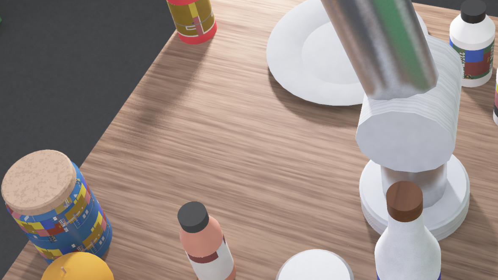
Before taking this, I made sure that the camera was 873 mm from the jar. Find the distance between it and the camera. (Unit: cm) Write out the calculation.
Distance from the camera ≈ 87.3 cm (from the question)
No estimate is needed, so the answer is 87.3 cm.
